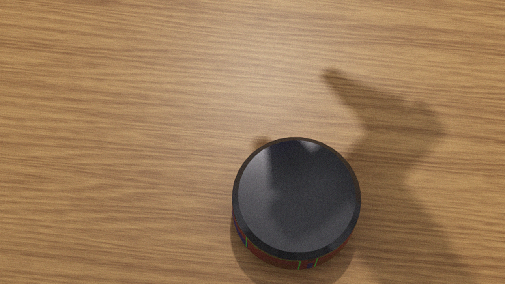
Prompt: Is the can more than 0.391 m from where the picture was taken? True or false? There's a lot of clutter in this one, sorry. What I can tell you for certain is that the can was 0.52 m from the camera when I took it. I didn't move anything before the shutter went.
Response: true

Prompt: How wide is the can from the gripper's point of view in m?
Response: For the can, the width is 0.076 m.

